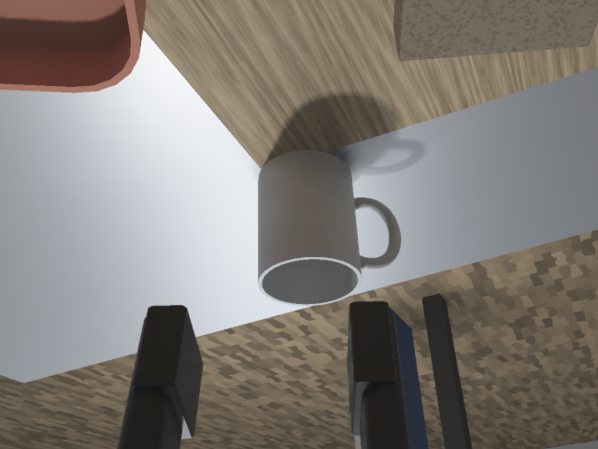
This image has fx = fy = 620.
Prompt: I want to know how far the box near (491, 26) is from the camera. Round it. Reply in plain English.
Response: Maybe 36 centimetres.

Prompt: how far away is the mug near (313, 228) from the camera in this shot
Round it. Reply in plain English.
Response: About 46 centimetres from the camera.

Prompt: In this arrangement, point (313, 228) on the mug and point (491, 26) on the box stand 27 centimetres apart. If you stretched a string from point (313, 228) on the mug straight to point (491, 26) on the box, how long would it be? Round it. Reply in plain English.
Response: That's given as 27 centimetres.

